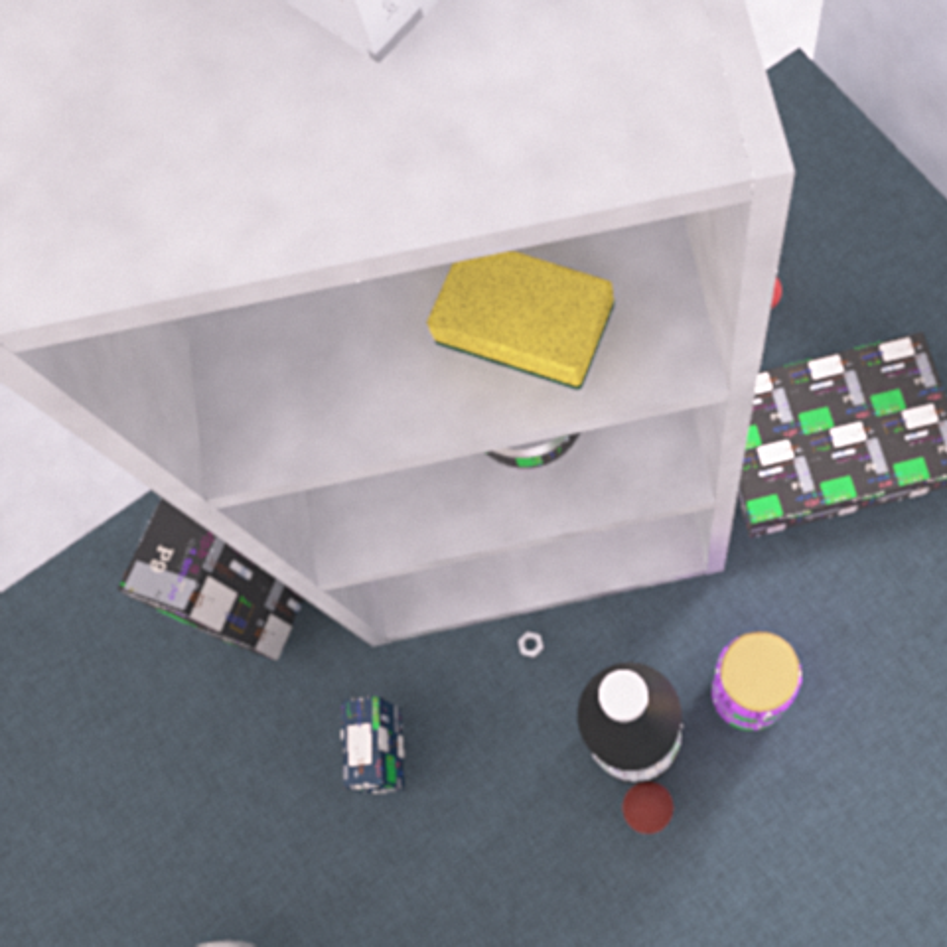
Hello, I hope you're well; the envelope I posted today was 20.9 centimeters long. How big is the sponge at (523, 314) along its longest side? It comes to about 9.1 centimeters.
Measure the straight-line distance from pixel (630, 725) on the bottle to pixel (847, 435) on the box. They're about 39.8 centimeters apart.
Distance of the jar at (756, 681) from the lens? Looks like 93.8 centimeters.
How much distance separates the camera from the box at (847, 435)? It's about 108.8 centimeters away.
